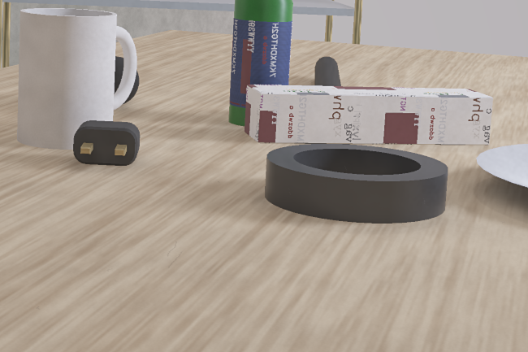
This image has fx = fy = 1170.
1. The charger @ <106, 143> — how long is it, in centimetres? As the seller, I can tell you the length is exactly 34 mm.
3.4 cm
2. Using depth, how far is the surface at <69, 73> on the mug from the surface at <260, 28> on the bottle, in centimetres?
approximately 14.8 cm
